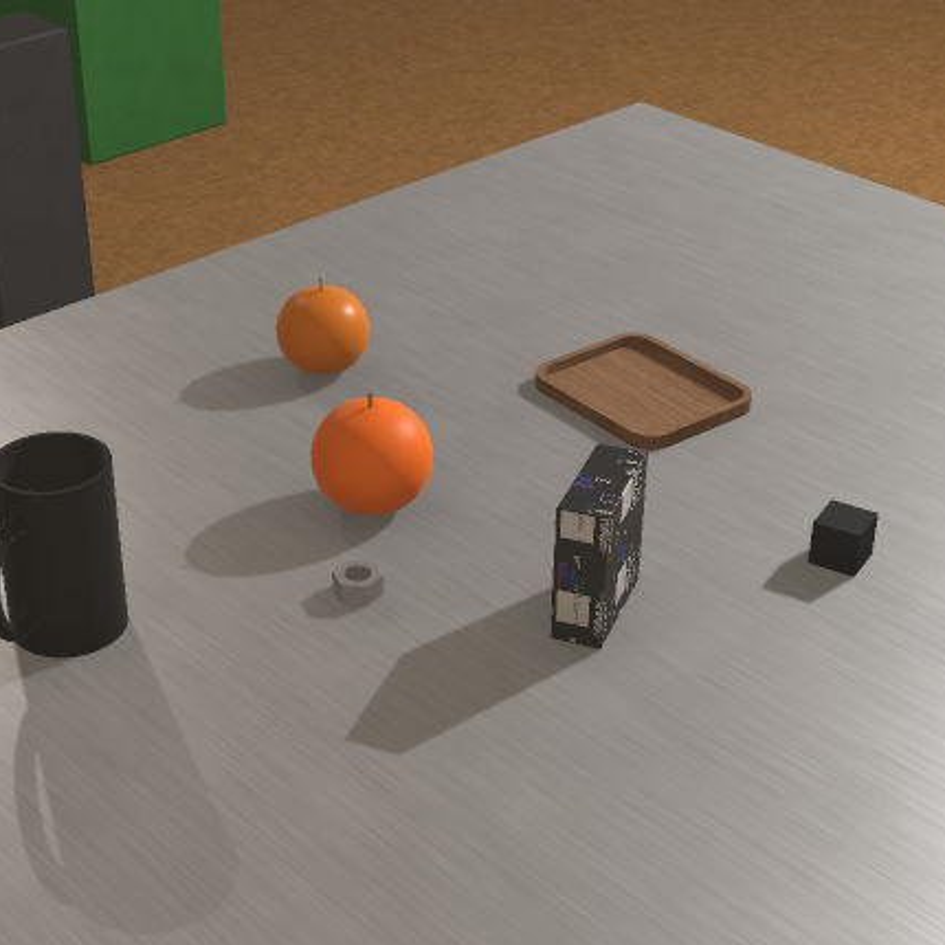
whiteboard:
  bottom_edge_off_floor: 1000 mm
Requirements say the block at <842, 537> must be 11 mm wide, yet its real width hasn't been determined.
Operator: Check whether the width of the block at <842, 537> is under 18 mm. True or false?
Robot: False
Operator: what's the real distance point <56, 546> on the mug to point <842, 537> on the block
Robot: 445 mm
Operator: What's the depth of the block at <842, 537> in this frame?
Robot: 1077 mm
